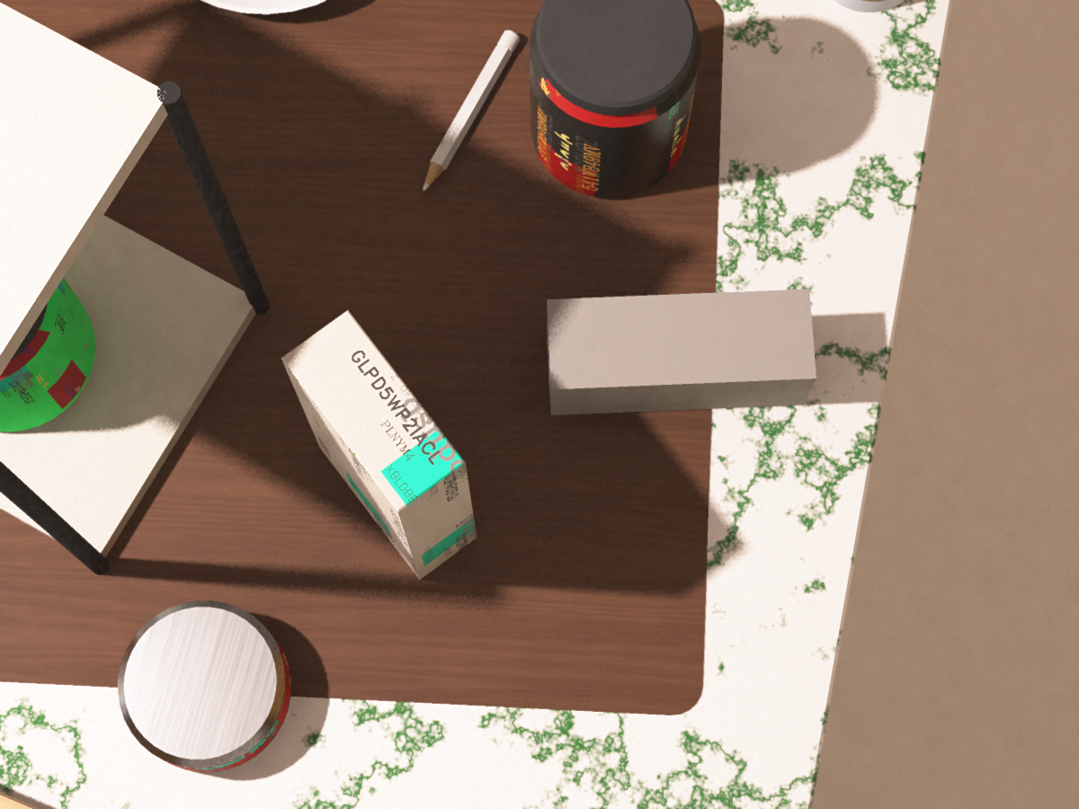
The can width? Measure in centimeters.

Roughly 8.7 centimeters.

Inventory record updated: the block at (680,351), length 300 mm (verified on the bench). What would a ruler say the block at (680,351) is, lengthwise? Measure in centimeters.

30 centimeters.

